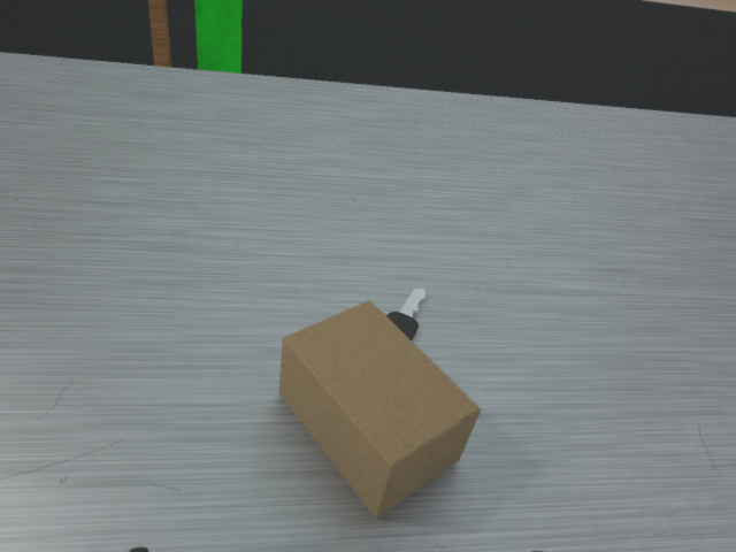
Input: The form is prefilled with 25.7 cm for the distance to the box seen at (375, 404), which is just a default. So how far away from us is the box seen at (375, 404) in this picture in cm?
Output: 22.9 cm
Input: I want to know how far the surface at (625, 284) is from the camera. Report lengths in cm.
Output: 37.5 cm
